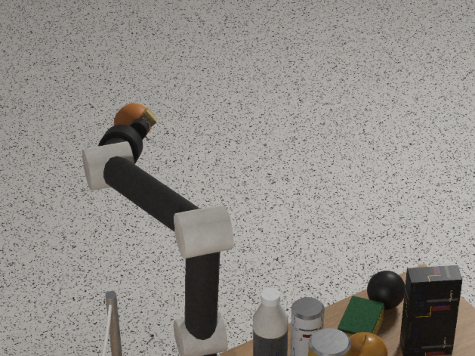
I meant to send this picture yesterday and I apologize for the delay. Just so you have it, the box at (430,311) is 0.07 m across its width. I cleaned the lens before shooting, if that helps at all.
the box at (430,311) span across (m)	0.07
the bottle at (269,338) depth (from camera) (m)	1.67
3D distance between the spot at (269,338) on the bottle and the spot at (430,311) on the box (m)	0.21
